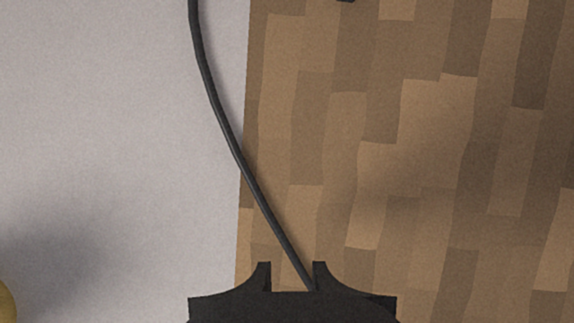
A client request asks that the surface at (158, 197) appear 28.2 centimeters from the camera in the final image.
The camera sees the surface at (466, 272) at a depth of 18.4 centimeters.
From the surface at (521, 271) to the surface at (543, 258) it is 1.3 centimeters.
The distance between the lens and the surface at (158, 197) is 18.2 centimeters.
